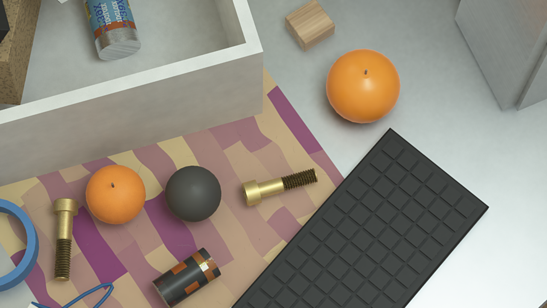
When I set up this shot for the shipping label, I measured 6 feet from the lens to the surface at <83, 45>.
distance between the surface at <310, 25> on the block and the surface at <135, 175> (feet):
1
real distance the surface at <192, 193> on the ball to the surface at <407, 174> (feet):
1
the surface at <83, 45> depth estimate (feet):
6
